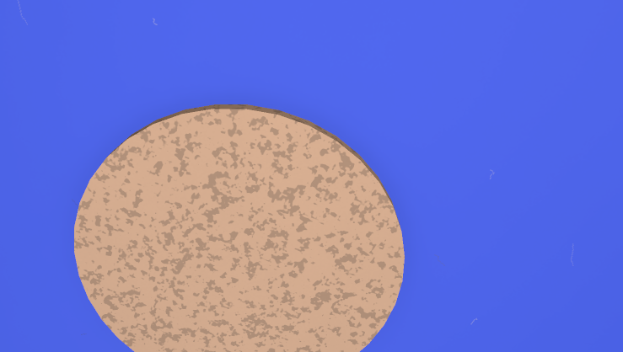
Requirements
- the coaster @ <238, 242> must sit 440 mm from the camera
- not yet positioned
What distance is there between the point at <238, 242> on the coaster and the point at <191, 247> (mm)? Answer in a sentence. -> The direct distance between the point at <238, 242> on the coaster and the point at <191, 247> works out to 14 mm.
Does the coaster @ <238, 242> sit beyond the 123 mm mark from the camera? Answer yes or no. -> yes
